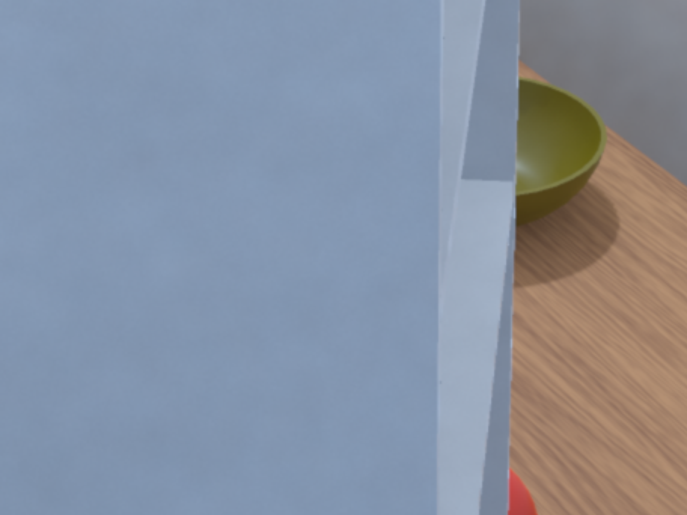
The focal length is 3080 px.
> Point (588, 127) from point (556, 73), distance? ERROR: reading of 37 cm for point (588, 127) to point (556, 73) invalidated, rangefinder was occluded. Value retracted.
35 cm
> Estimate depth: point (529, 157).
169.8 cm
